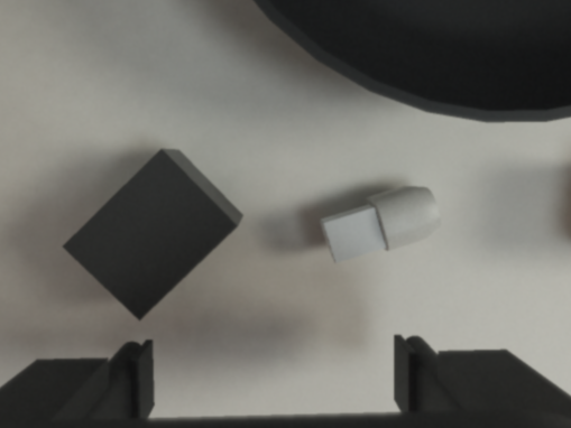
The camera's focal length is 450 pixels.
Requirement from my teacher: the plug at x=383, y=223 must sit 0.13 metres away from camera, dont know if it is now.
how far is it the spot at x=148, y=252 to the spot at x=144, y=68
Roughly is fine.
0.07 metres
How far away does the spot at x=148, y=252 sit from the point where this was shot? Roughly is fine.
0.14 metres
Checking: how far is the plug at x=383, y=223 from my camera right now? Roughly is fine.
0.15 metres
